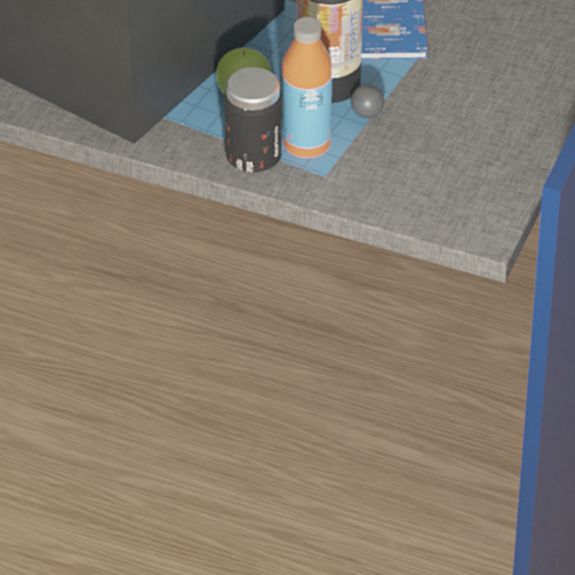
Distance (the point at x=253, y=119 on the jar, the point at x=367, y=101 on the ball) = 17 cm
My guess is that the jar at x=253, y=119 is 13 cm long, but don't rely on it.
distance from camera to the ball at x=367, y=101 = 342 cm
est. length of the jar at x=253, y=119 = 12 cm
